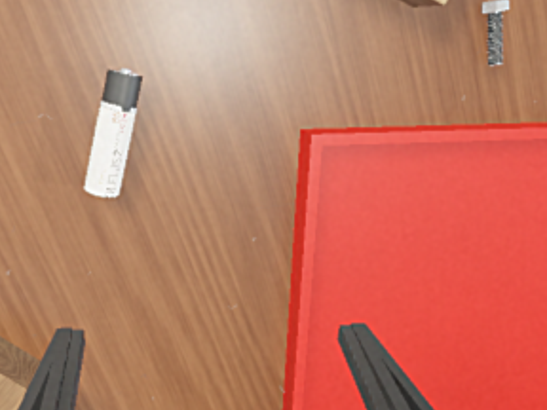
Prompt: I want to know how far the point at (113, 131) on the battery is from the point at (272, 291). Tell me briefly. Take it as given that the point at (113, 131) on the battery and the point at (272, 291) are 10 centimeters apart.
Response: 10 centimeters

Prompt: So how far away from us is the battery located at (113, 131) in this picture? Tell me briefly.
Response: Depth: 18.5 centimeters.

